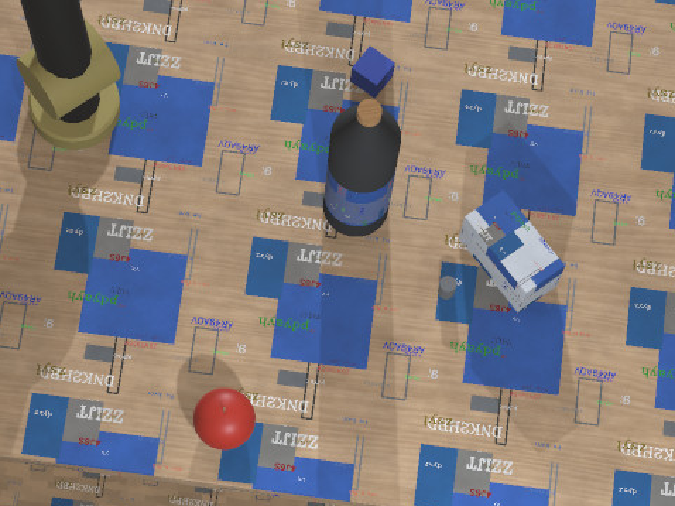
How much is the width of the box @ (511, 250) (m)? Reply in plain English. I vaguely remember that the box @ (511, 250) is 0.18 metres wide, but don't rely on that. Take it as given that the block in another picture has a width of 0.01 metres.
Around 0.09 metres, I'd say.
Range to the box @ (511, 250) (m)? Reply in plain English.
I'd say 2.81 metres.
